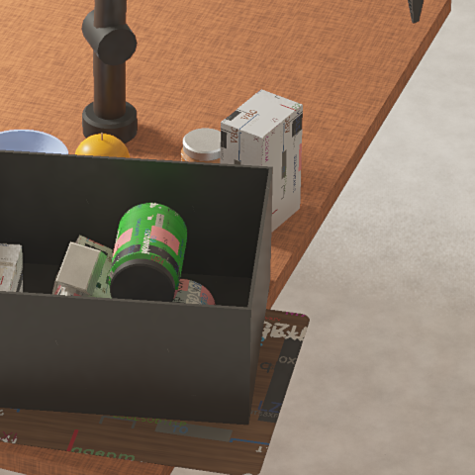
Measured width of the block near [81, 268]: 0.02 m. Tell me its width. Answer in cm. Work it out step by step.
Actual span = 2.0 cm (given)
So the width is 2.0 cm.
